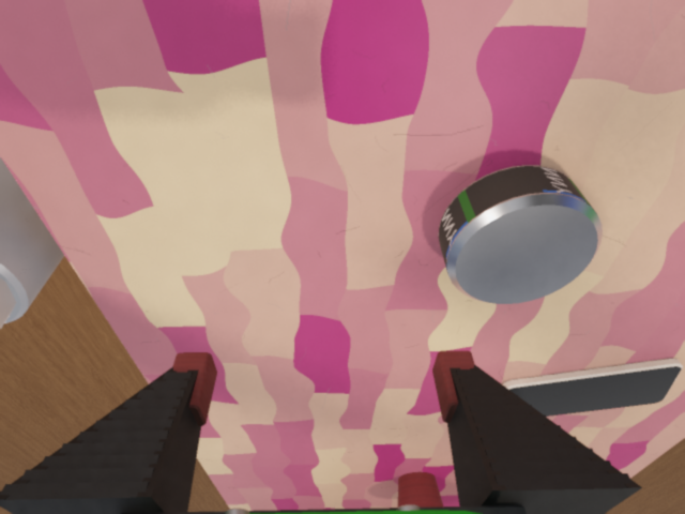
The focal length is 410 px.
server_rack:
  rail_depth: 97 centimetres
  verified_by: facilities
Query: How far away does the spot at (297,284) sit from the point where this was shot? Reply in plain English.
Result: The z-distance from the camera to the spot at (297,284) is 29.5 centimetres.
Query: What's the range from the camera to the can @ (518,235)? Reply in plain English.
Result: The can @ (518,235) has a depth from the camera of 21.9 centimetres.
